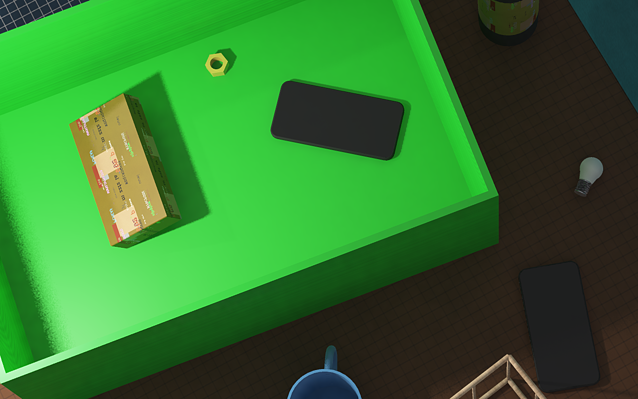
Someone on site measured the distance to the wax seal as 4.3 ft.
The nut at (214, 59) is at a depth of 8.1 ft.
